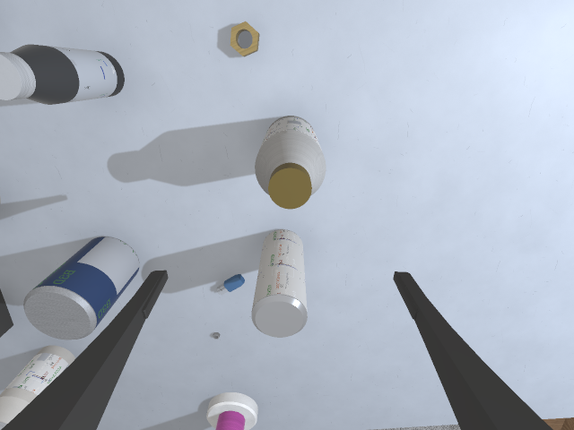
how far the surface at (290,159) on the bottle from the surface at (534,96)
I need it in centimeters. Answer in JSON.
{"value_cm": 29}
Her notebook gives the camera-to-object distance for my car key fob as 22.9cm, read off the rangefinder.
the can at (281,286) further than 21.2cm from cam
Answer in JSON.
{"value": true}
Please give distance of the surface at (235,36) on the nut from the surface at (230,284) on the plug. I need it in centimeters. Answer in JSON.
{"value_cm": 29.6}
